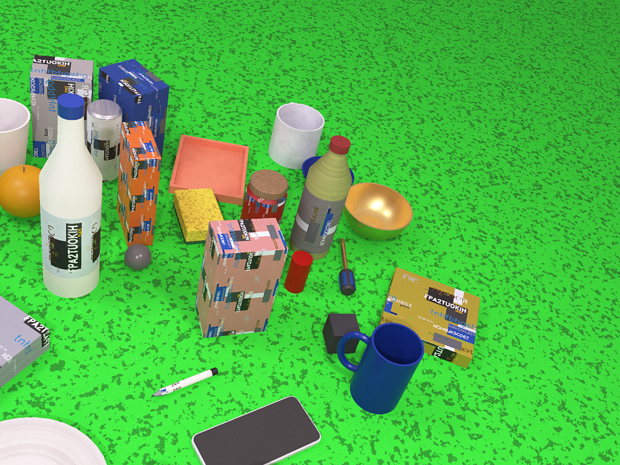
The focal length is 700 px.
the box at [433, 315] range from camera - 1081 millimetres
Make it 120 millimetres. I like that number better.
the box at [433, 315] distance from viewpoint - 1081 millimetres
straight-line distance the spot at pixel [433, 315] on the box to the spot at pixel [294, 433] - 308 millimetres
